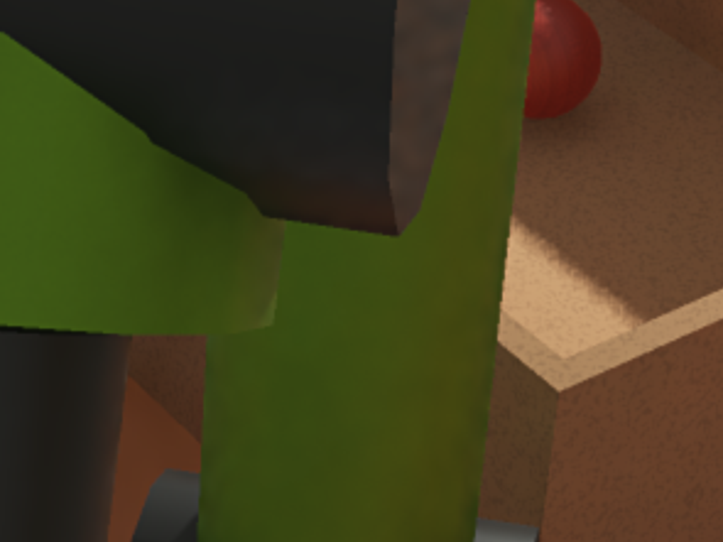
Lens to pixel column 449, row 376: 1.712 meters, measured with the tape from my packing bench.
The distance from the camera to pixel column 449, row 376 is 1.712 meters.
